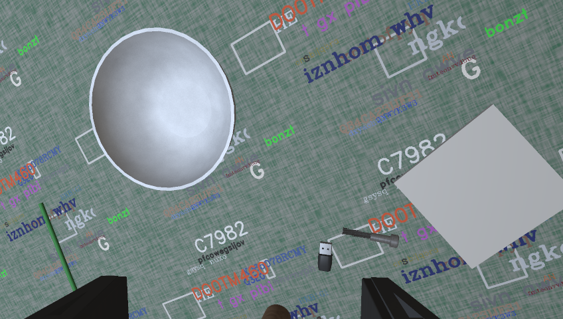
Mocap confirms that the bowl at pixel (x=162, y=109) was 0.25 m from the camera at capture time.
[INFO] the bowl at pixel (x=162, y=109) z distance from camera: 0.25 m.
